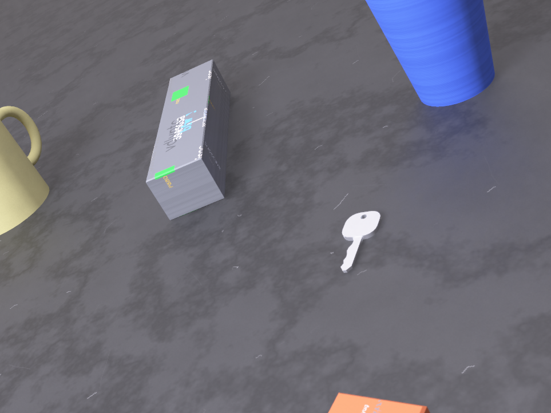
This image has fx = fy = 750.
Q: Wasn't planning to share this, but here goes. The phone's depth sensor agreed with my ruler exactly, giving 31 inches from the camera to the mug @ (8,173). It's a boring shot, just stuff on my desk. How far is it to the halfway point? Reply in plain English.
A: That would be 15.5 inches.
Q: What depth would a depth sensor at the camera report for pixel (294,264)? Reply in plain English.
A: 20.7 inches.
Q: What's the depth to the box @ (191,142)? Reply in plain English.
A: 25.9 inches.
